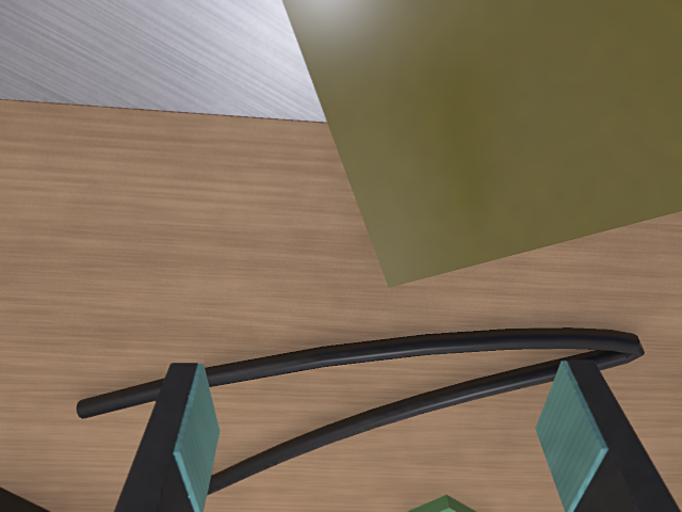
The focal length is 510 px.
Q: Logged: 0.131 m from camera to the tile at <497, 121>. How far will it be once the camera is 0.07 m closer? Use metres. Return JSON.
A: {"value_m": 0.061}
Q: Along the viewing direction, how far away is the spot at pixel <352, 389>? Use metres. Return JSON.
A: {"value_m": 0.21}
